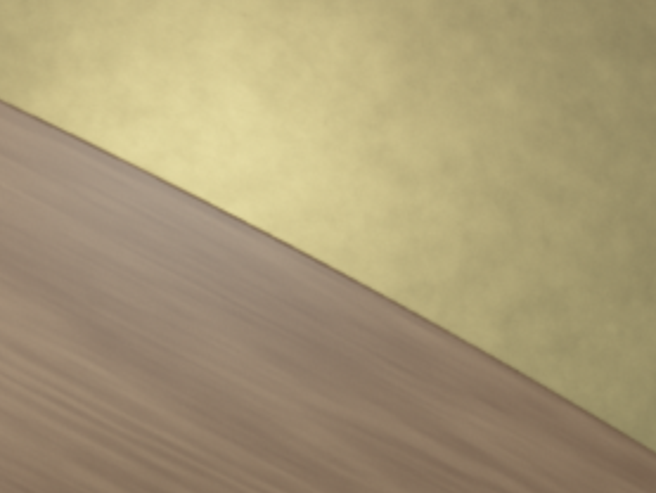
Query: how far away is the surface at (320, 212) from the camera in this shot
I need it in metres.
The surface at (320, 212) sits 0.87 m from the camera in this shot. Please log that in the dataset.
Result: 0.87
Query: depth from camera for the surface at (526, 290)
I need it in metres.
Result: 0.923
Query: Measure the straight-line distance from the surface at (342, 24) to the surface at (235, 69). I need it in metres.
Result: 0.148
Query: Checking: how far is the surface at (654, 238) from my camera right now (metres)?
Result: 0.973
